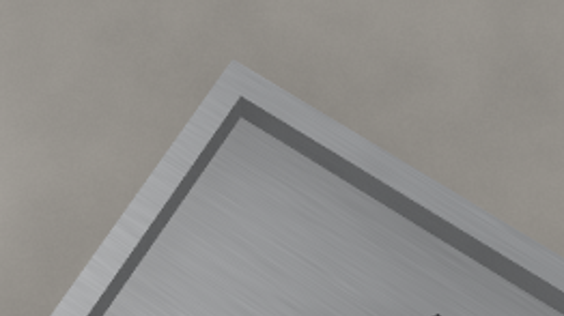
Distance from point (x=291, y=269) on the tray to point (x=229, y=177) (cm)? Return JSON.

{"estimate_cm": 2.7}

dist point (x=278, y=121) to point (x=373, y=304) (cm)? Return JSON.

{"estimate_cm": 4.9}

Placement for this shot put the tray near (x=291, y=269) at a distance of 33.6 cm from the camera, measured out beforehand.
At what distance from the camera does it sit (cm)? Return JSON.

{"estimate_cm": 33.6}

